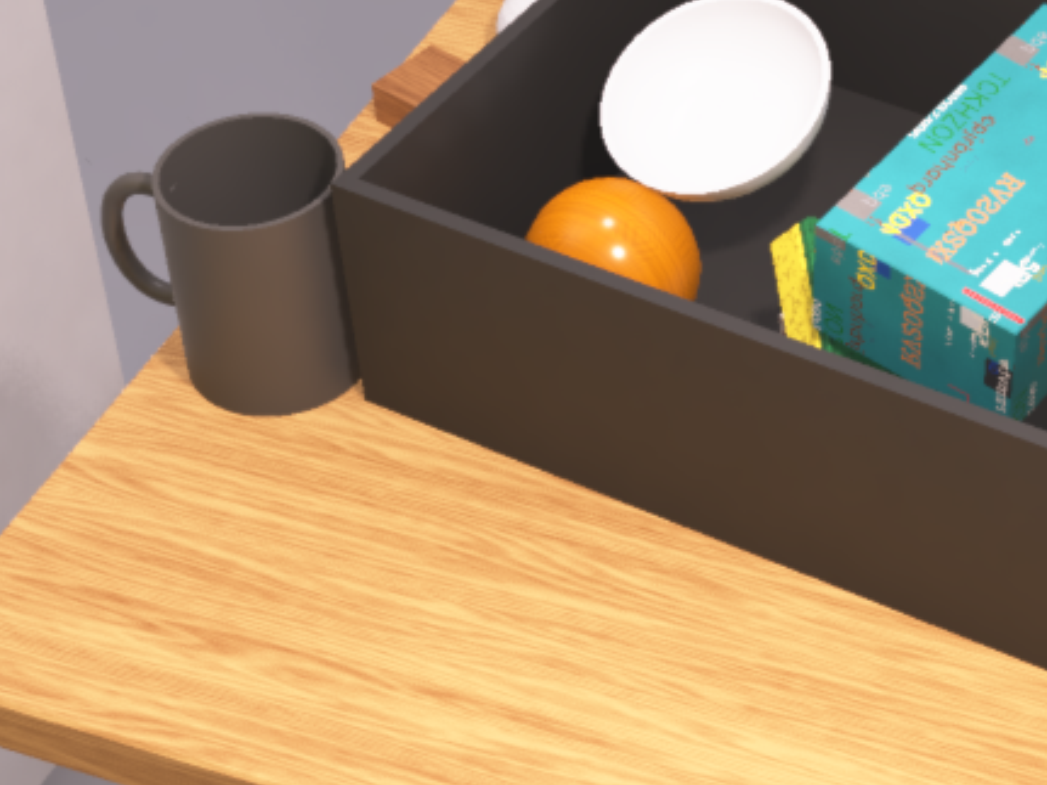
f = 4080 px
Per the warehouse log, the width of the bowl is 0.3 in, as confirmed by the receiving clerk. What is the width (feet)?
It looks closer to 0.3 feet, so I'd double-check that 0.3 in.
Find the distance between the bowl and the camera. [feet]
5.9 feet
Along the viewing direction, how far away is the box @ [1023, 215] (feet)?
5.4 feet
